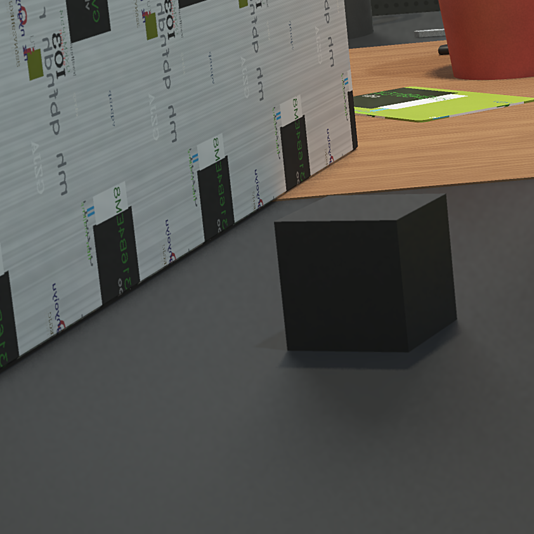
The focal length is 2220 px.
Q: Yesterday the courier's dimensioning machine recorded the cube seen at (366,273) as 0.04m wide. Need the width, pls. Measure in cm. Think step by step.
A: True span: about 4.0 cm (your figure)
There's nothing to calculate: the width is 4.0 cm.
